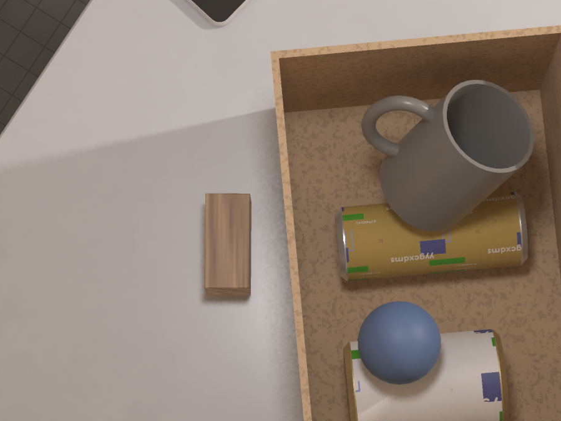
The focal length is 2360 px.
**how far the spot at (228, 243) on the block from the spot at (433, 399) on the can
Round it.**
0.2 m

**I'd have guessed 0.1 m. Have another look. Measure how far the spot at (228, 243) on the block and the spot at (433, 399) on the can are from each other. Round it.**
0.2 m

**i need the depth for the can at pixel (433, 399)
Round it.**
1.6 m

